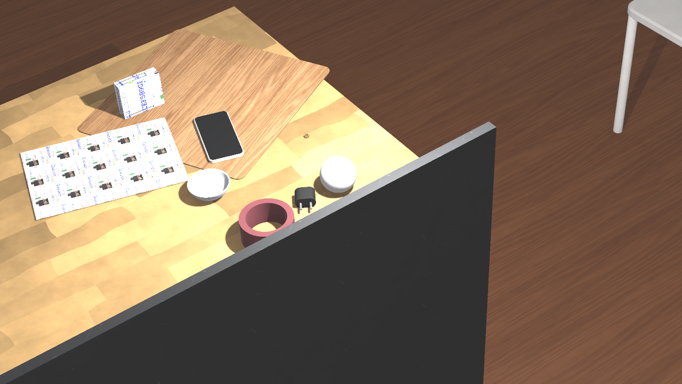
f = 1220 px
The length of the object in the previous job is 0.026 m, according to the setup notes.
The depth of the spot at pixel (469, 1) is 4.4 m.
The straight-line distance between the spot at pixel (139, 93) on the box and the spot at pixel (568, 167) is 1.6 m.
